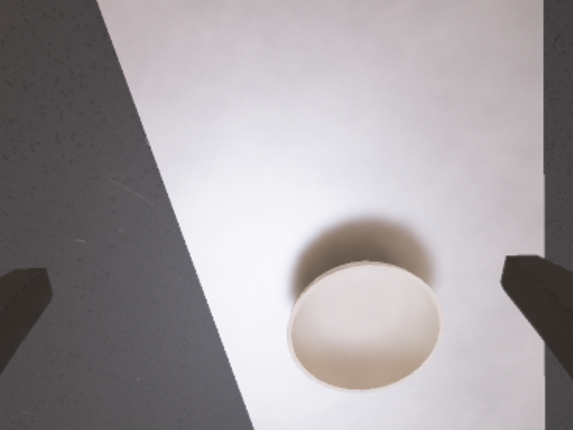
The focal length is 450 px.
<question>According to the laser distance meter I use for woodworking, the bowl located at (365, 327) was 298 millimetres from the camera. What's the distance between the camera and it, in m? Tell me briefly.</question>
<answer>In camera coordinates, the bowl located at (365, 327) has a depth of 0.298 metres.</answer>
